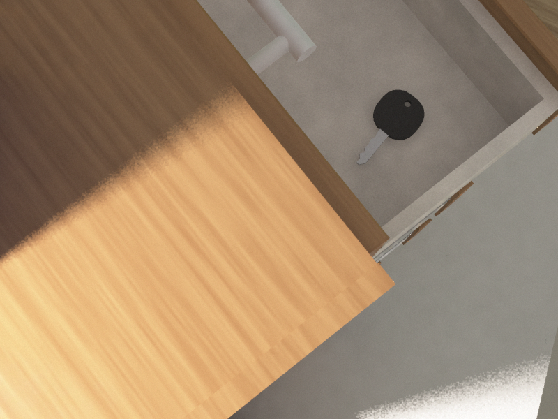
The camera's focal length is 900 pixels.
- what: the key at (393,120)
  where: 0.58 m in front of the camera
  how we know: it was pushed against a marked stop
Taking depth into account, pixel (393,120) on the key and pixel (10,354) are 0.307 m apart.
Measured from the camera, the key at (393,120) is 0.58 m away.
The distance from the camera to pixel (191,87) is 0.378 m.
